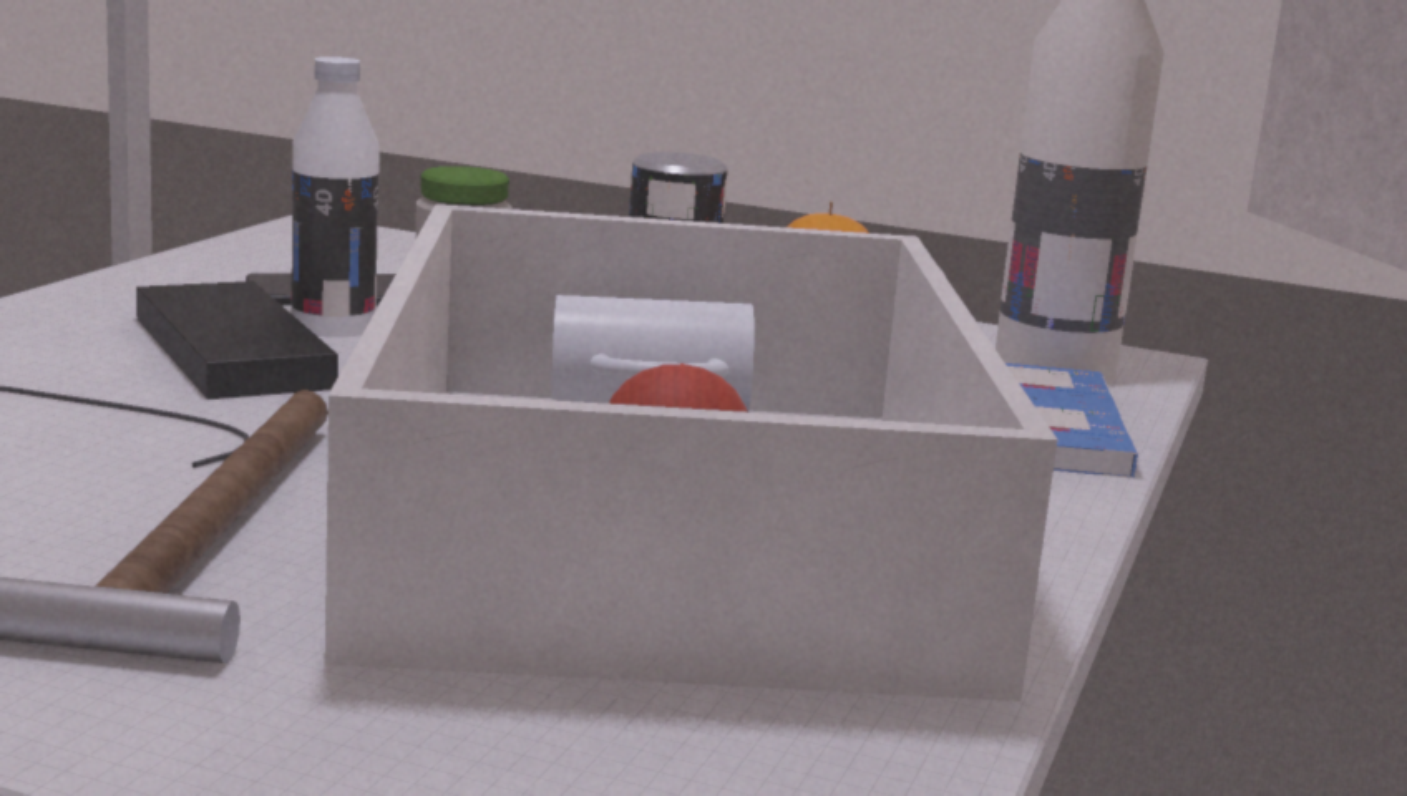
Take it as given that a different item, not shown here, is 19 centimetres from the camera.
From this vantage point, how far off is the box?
It's 113.7 centimetres away.
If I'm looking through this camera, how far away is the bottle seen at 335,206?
Approximately 122.2 centimetres.
